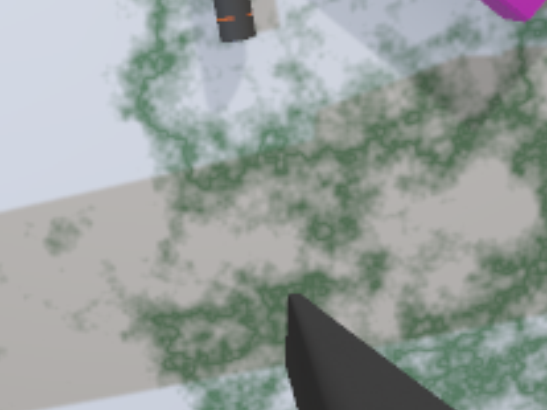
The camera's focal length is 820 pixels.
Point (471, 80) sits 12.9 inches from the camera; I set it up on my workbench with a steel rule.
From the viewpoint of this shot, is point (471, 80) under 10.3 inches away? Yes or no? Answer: No.
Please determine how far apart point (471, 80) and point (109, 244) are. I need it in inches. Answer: It comes to 6.1 inches.
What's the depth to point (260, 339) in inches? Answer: 13.6 inches from the camera.
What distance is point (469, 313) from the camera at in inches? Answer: It's 14 inches away.
